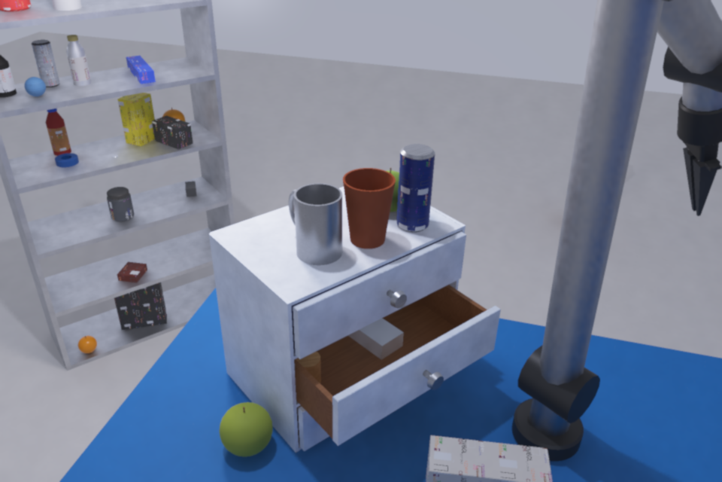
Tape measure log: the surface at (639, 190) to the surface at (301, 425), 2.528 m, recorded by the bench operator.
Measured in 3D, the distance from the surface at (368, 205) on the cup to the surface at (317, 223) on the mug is 0.066 m.
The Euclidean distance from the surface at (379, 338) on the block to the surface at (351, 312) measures 0.11 m.
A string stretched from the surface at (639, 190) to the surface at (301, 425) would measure 2.528 m.
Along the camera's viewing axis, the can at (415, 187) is 0.79 m out.
